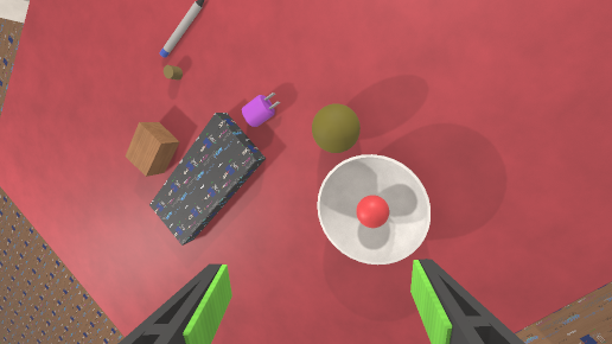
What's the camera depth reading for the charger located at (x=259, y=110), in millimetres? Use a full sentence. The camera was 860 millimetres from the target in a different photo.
The distance from the camera to the charger located at (x=259, y=110) is 380 mm.
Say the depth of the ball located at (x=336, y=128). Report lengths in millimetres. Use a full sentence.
The distance from the camera to the ball located at (x=336, y=128) is 310 mm.
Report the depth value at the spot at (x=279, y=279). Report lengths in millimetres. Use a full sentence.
The distance from the camera to the spot at (x=279, y=279) is 447 mm.
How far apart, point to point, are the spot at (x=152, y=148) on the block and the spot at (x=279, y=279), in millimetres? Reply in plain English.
Straight-line distance, the spot at (x=152, y=148) on the block to the spot at (x=279, y=279): 277 mm.
